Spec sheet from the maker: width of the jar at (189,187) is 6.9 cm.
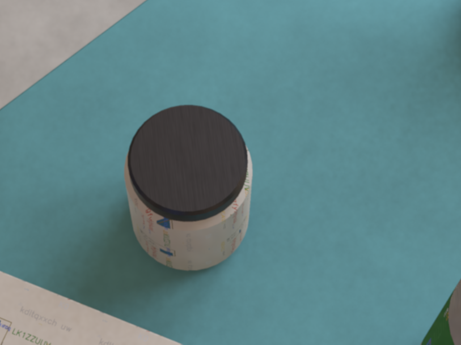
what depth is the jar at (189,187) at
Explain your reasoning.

Actual span = 6.9 cm (from the question)
Edge pixels: (126, 187), (250, 187)
Span in pixels = 250 − 126 = 124 px
Focal length ≈ 1220 px
Distance from the camera = focal length × actual span / span in pixels = 1220 × 6.9 / 124 = 67.9 cm
